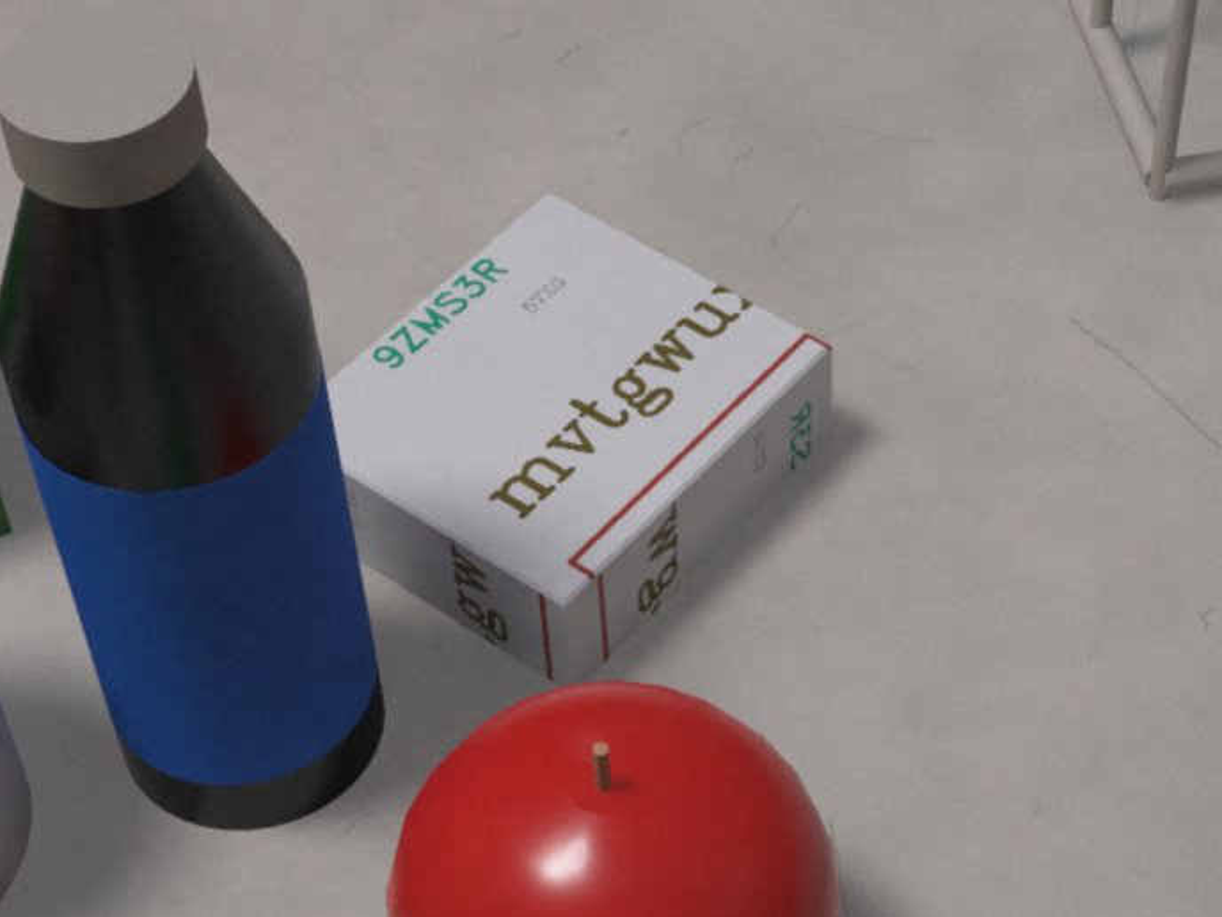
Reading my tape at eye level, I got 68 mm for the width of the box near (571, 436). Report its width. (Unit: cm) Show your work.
Actual size: about 6.8 cm (given)
So the width is 6.8 cm.
